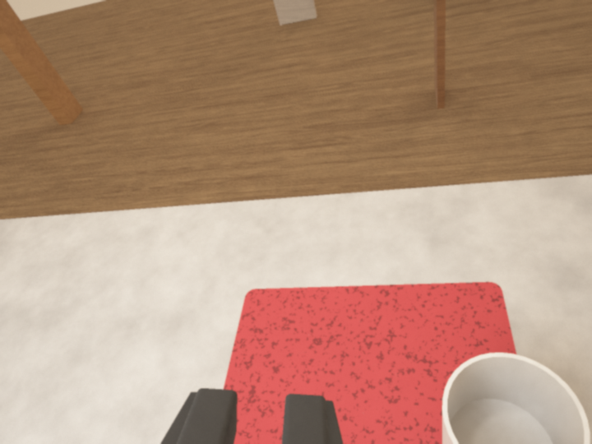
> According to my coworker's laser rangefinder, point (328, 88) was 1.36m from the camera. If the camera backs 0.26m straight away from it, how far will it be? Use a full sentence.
That would be 1.62m.
